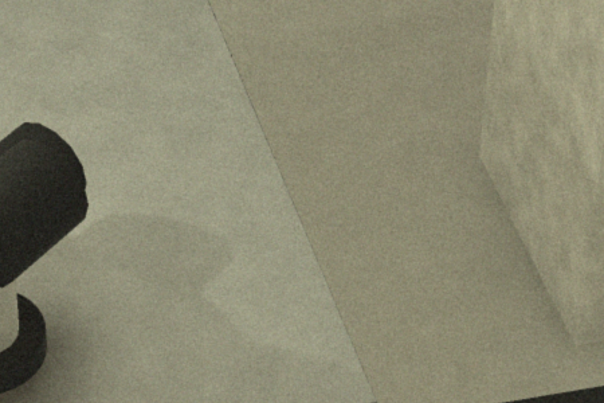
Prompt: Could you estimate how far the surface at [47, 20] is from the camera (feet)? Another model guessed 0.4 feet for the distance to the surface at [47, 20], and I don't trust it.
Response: 11.1 feet.

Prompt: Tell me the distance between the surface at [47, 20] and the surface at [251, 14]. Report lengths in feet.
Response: 5 feet.

